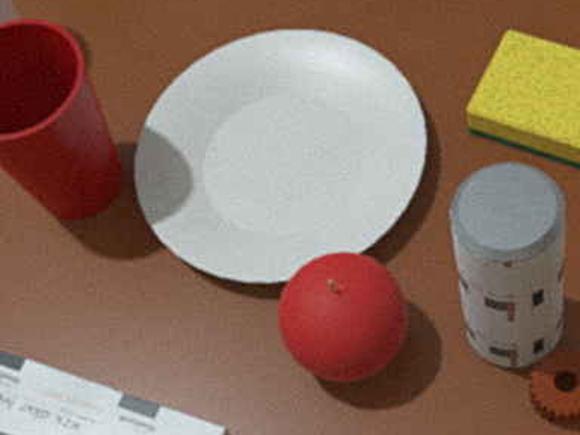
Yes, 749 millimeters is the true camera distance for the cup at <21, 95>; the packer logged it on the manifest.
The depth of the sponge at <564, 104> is 715 millimeters.
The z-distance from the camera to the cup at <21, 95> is 749 millimeters.
